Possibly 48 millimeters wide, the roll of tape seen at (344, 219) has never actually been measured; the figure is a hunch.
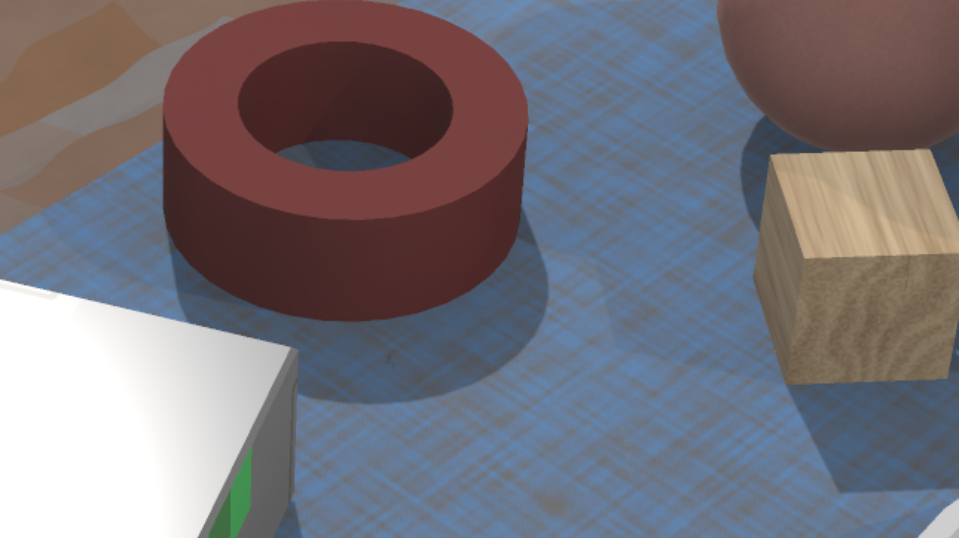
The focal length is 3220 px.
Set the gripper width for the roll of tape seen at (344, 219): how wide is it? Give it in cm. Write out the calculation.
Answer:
Depth ≈ 47.1 cm
Endpoints: (162, 161), (524, 161)
Apparent size = 524 - 162 = 362 px
True size = depth * apparent size / focal length = 47.1 * 362 / 3220 = 5.3 cm
